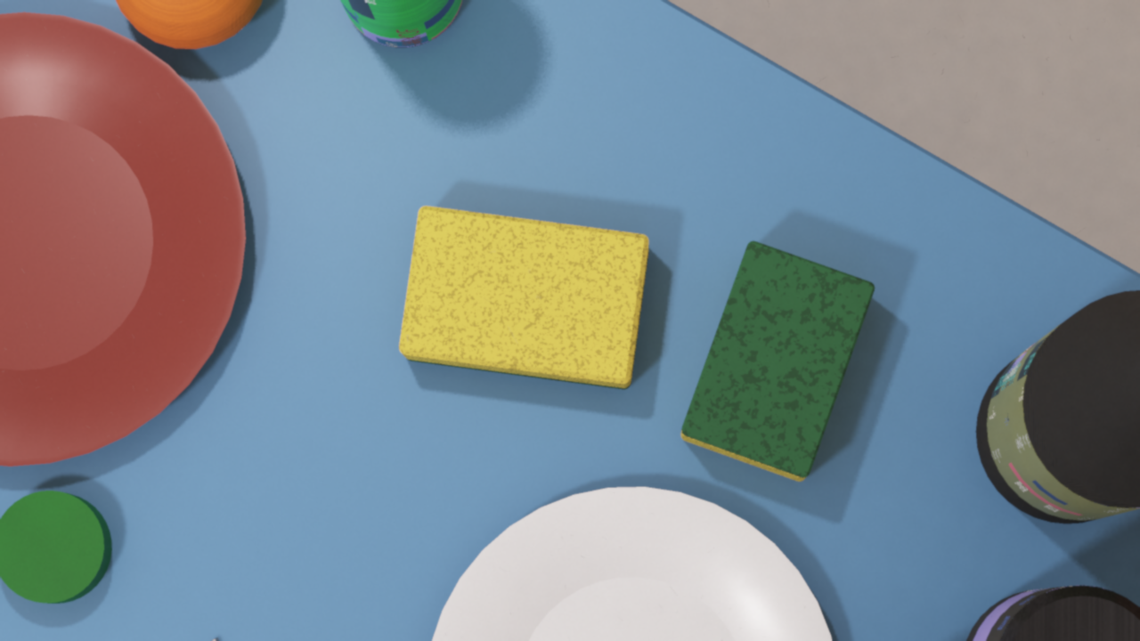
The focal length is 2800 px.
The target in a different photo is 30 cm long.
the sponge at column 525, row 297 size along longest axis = 10 cm
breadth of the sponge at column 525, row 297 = 6 cm
